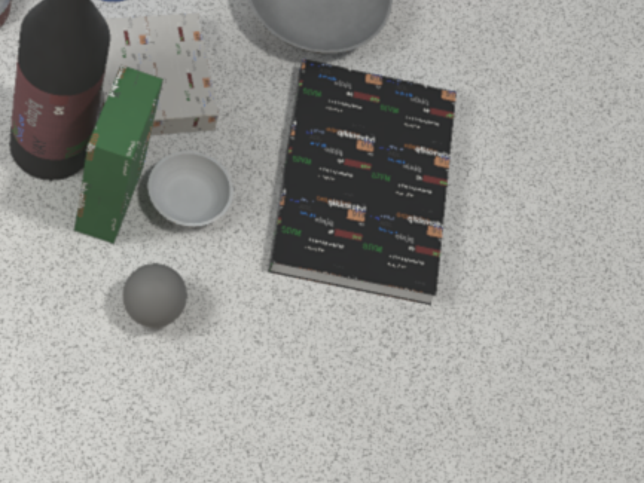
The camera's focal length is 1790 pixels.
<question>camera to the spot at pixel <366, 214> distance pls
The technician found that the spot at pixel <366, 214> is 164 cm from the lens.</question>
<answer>164 cm</answer>
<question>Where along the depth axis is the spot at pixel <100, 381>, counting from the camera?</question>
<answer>154 cm</answer>
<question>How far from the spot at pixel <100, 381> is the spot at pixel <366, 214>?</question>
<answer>29 cm</answer>
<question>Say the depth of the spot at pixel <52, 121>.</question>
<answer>152 cm</answer>
